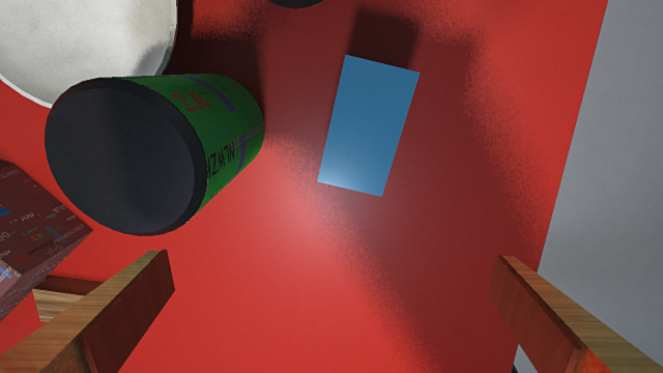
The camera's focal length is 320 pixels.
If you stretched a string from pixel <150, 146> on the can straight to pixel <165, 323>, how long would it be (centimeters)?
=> 25.3
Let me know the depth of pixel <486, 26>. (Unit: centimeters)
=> 20.9
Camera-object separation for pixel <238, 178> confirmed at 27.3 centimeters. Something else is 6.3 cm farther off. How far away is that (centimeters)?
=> 33.6
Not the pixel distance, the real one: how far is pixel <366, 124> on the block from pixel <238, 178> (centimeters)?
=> 13.1
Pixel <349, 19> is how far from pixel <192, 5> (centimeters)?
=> 11.4
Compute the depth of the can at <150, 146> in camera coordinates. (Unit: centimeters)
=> 14.4
